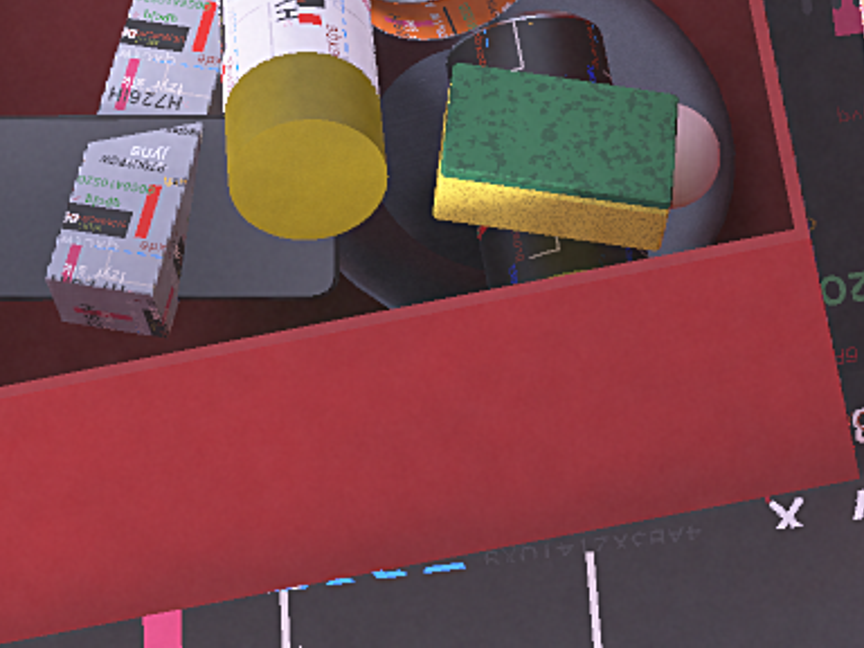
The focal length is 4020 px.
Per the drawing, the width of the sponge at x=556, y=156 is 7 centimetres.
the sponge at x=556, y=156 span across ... 7 centimetres
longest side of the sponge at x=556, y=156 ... 10 centimetres
